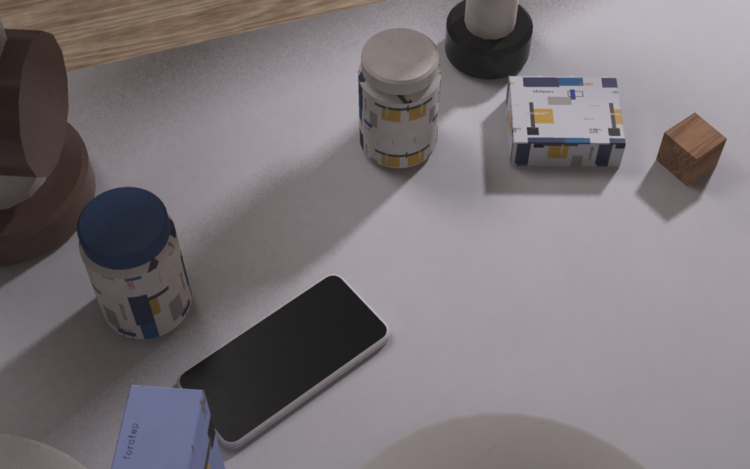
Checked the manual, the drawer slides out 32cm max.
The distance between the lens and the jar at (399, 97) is 82.8cm.
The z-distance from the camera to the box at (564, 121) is 88.7cm.
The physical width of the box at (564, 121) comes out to 8.9cm.
